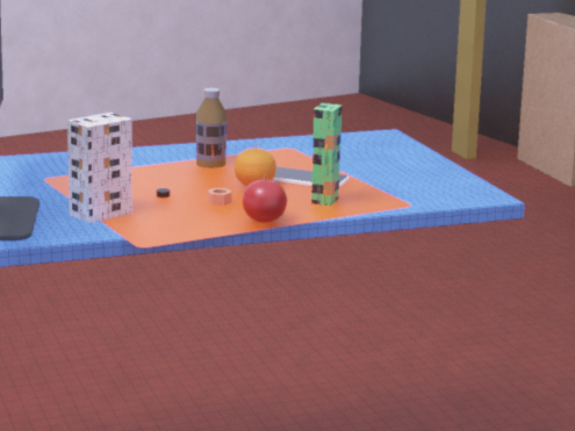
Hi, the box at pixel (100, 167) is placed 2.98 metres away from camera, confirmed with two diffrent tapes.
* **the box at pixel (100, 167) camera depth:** 2.98 metres
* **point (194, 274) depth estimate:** 5.45 metres
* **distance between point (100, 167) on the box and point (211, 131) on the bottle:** 0.47 metres
